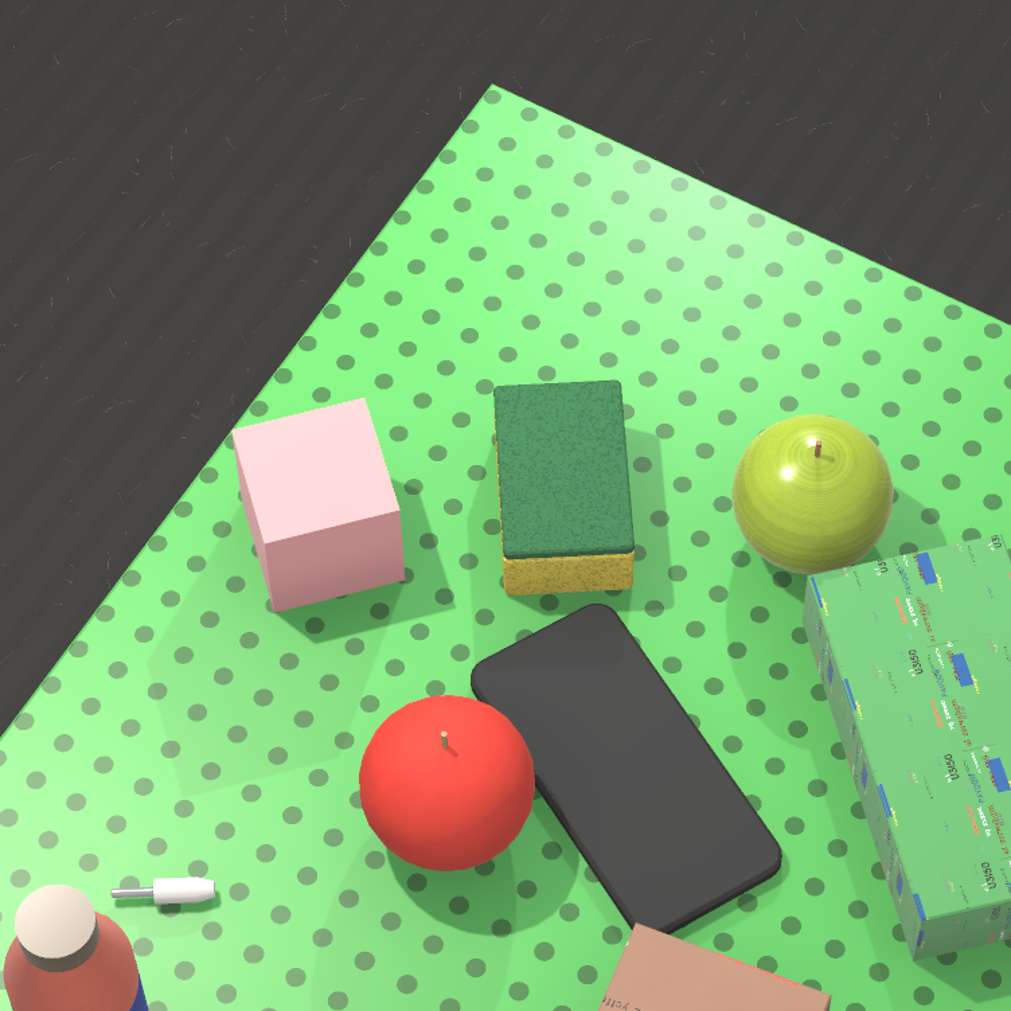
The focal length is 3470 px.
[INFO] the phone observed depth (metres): 1.47
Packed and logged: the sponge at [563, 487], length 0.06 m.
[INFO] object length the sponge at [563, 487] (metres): 0.06
